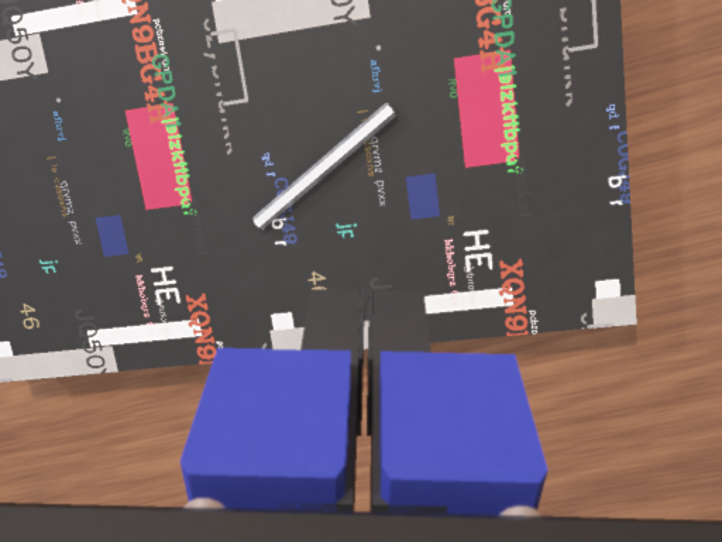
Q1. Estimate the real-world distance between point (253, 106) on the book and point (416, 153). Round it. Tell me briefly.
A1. Roughly 2 in.

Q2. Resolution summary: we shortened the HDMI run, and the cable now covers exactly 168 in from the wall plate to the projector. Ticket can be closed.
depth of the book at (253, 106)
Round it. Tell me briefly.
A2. It's about 7 in away.

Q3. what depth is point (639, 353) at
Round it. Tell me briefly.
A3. About 8 in from the camera.

